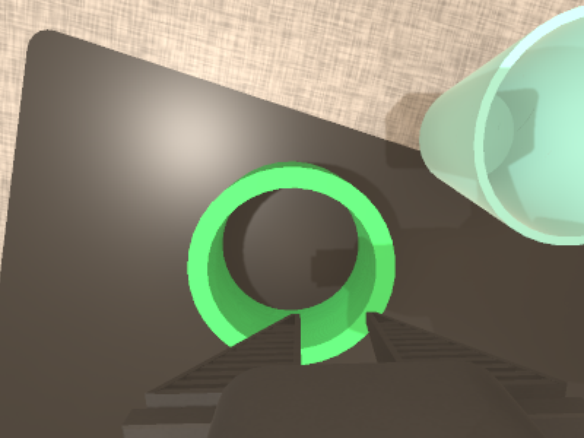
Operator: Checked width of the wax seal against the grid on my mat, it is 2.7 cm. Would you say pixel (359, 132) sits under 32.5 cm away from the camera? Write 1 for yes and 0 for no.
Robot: 1
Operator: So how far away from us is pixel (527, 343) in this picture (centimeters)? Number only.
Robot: 24.8
